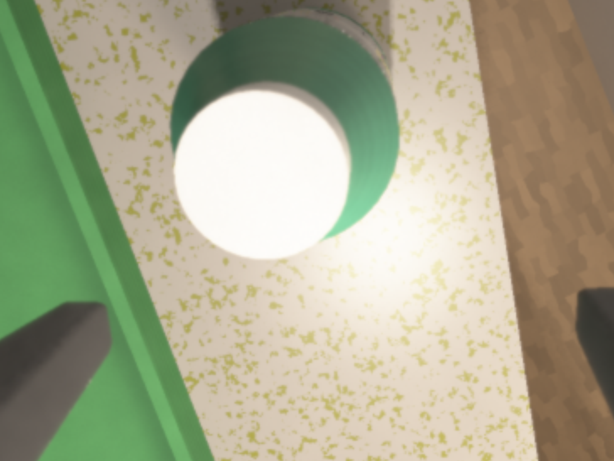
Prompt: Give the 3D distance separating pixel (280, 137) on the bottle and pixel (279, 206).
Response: Around 1.2cm

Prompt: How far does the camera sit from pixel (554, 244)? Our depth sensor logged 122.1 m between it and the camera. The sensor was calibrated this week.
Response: 122.1 m can't be right. It looks like about 122.1cm.

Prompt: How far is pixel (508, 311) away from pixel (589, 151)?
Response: Around 99cm

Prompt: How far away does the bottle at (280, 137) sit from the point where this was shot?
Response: Around 13.2cm

